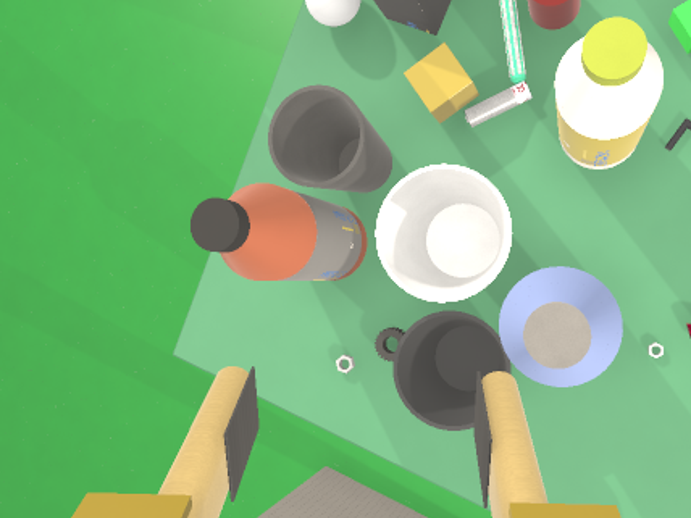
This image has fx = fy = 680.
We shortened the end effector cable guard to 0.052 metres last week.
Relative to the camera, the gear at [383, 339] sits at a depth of 0.531 metres.
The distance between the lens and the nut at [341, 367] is 0.549 metres.
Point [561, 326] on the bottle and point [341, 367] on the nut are 0.273 metres apart.
